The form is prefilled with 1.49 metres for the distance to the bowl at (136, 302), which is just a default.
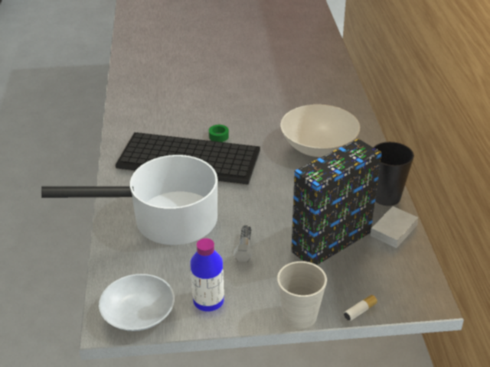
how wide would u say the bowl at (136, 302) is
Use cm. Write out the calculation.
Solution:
Distance ≈ 128.5 cm
Edge pixels: (99, 302), (174, 302)
Apparent size = 174 − 99 = 75 px
Focal length ≈ 740 px
Real size = distance × apparent size ÷ focal length = 128.5 × 75 ÷ 740 = 13.0 cm
